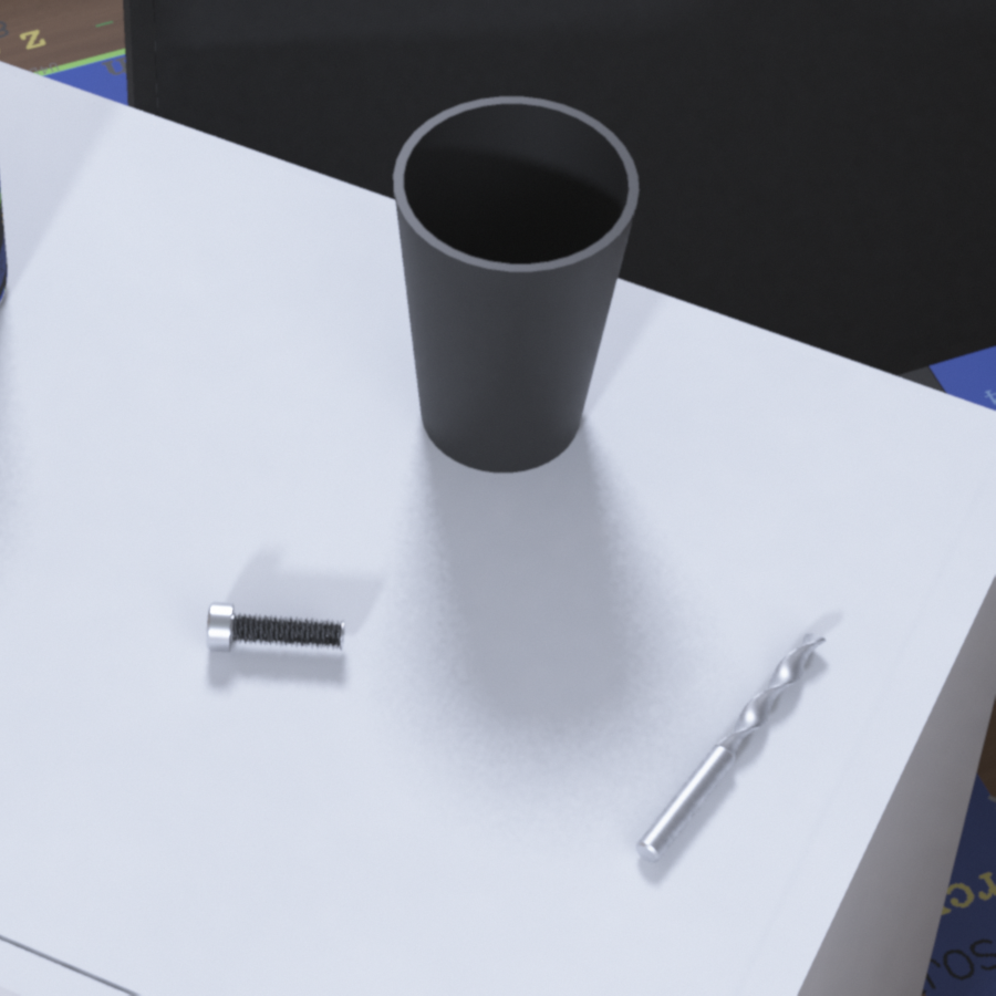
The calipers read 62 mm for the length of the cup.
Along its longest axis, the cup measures 62 mm.
